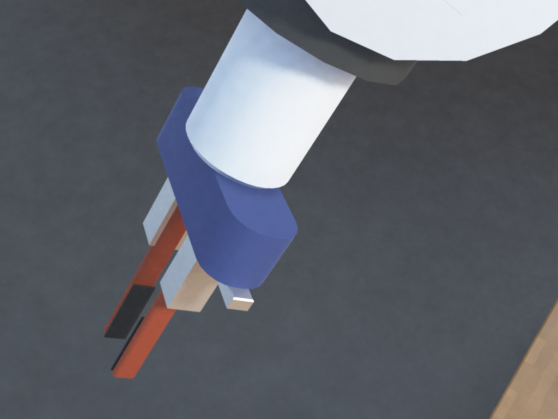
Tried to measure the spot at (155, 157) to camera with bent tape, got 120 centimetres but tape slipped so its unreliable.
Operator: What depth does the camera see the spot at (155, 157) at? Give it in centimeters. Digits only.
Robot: 198.3
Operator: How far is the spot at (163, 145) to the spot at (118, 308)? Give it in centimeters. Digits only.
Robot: 8.5
